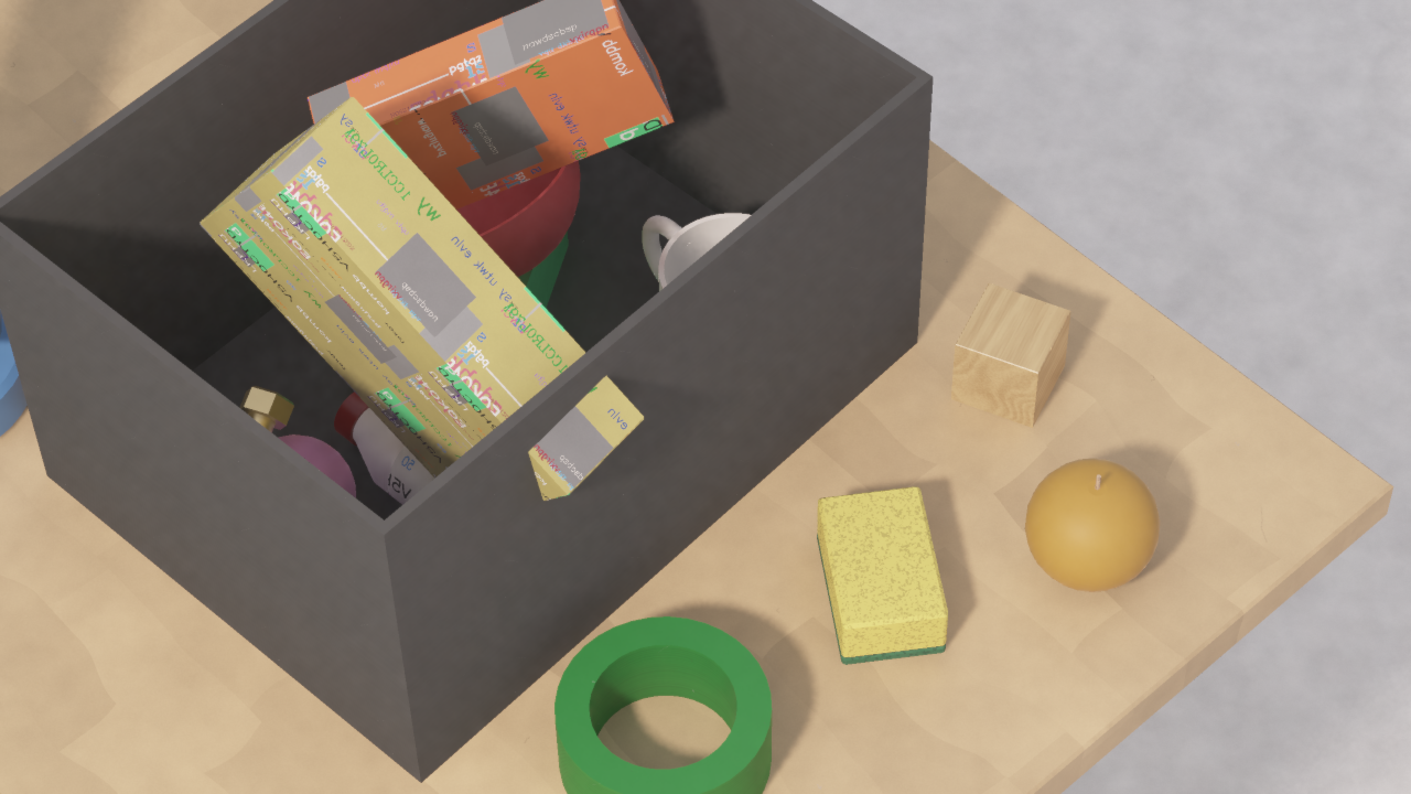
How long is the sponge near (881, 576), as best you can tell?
It comes to about 0.09 metres.
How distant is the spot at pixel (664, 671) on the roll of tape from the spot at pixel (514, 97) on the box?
It's about 0.31 metres.
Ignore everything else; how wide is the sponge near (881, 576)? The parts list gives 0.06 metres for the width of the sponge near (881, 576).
According to the information above, 0.06 metres.
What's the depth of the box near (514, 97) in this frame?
1.76 metres from the camera.
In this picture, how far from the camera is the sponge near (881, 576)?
1.77 metres from the camera.
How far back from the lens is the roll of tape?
The depth is 1.75 metres.
